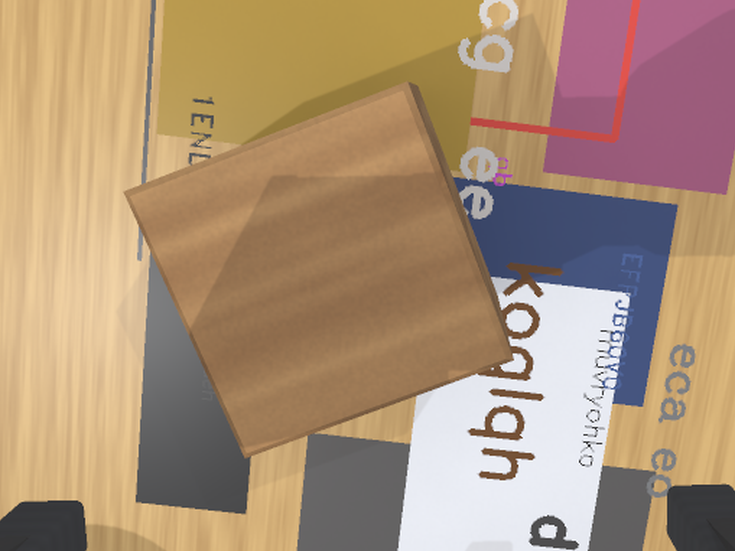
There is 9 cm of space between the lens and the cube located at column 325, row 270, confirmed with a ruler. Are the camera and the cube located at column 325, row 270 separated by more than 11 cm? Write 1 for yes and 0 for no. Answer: 0
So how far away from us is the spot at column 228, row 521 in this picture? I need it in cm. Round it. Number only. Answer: 13
